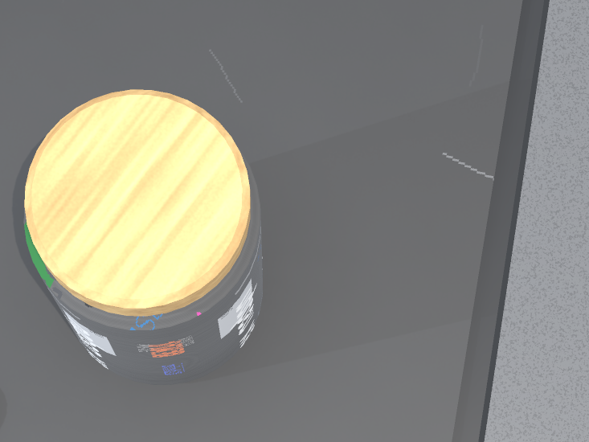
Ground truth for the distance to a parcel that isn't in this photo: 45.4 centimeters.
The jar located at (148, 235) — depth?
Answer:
~48.2 centimeters
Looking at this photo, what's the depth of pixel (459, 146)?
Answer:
~61.8 centimeters
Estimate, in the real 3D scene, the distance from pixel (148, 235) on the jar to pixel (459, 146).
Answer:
~16.5 centimeters
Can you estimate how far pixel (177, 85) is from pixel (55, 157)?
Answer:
~14 centimeters
